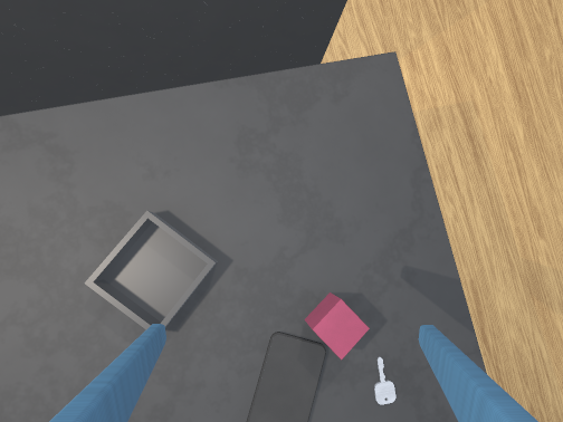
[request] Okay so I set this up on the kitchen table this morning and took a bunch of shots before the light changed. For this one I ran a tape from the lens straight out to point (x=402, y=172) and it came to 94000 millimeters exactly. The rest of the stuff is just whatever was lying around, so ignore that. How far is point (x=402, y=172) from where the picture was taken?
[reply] Roughly 421 millimeters. The 94000 millimeters figure must have the wrong number or unit.
